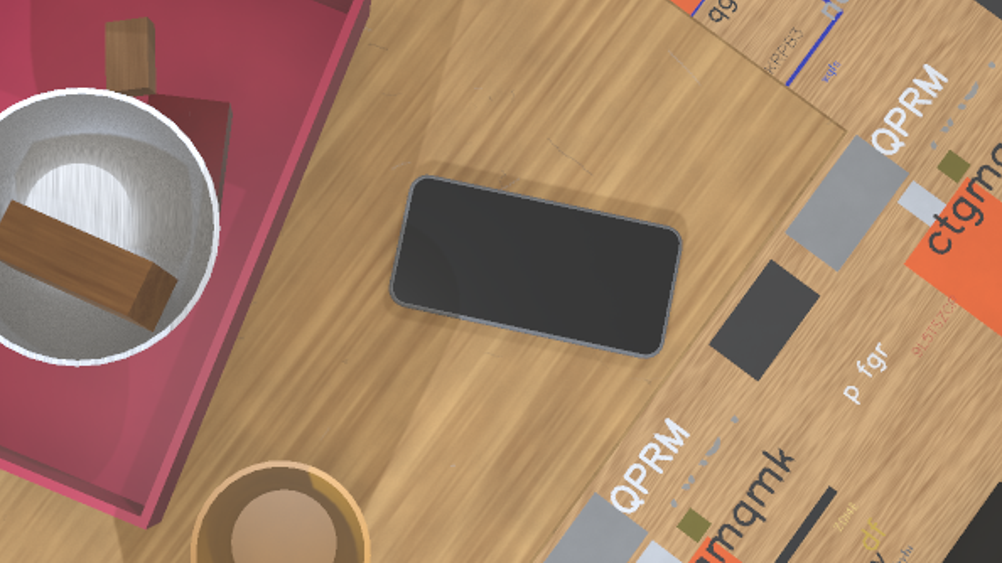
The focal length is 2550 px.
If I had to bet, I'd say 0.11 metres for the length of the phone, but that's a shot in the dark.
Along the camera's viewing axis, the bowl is 1.35 metres out.
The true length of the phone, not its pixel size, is 0.15 metres.
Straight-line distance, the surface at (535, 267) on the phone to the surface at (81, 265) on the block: 0.26 metres.
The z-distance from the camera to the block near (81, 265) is 1.28 metres.
